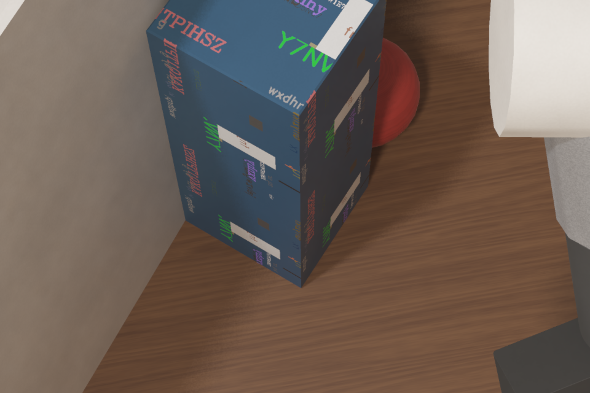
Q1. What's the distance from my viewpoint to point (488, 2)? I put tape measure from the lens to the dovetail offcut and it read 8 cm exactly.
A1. 80 cm

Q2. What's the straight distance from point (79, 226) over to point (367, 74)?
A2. 14 cm

